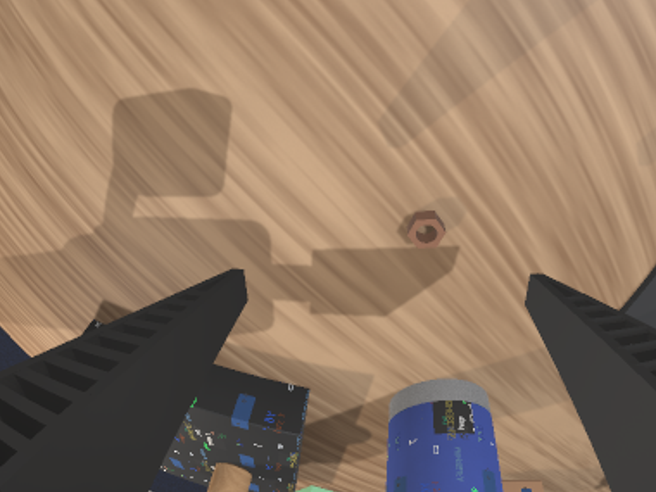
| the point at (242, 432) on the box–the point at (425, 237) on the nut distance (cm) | 15.9 |
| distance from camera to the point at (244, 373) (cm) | 21.9 |
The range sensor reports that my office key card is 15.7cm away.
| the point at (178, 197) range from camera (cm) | 15.4 |
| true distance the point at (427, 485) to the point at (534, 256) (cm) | 11.9 |
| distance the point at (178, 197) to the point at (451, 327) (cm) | 14.1 |
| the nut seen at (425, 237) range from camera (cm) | 14.1 |
